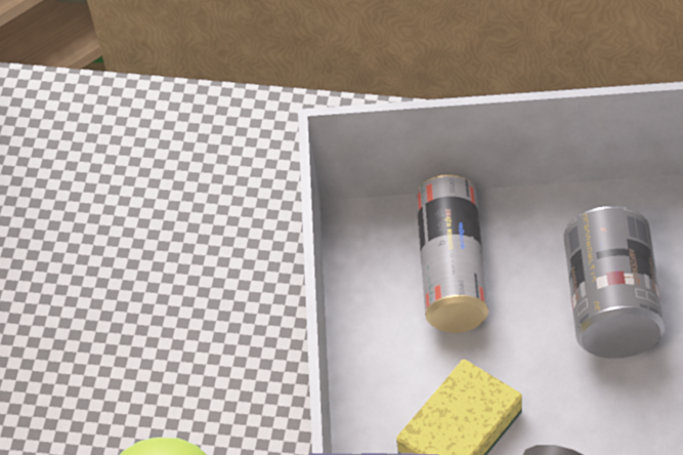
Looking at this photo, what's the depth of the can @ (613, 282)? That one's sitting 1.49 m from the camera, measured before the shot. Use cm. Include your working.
Distance = 149.0 cm (your figure)
No estimate is needed, so the answer is 149.0 cm.
